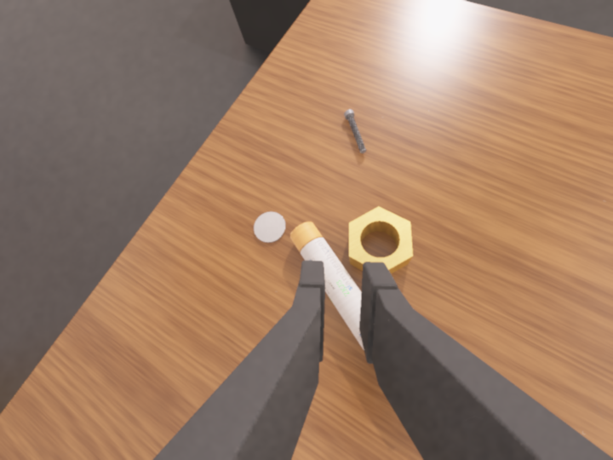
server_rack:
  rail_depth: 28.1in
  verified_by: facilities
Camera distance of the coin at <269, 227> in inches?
9.7in from the camera.
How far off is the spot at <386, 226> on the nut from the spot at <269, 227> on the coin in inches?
It's about 3.3in.
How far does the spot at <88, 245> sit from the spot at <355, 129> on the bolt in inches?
It's about 54.2in.
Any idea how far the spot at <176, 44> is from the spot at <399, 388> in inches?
75.2in
